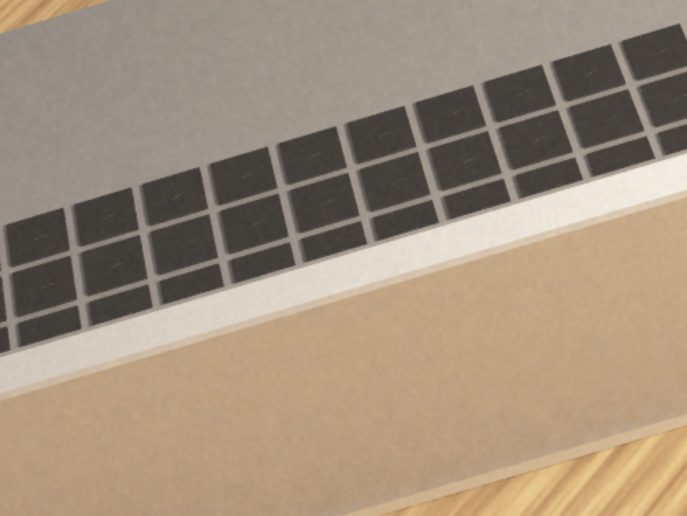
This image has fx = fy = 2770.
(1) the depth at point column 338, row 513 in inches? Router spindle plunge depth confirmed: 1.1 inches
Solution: 25.5 inches
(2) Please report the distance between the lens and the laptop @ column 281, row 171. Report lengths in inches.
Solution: 28.7 inches
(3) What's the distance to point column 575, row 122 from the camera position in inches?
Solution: 28.1 inches
